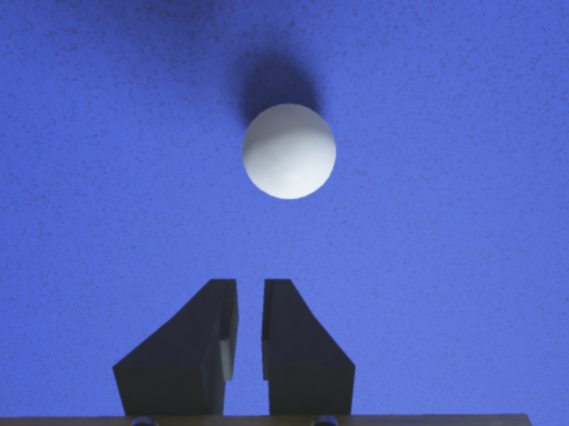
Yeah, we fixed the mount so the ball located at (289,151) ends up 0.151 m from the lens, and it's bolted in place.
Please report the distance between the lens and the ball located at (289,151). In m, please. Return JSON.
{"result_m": 0.151}
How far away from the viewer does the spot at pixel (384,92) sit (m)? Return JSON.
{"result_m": 0.172}
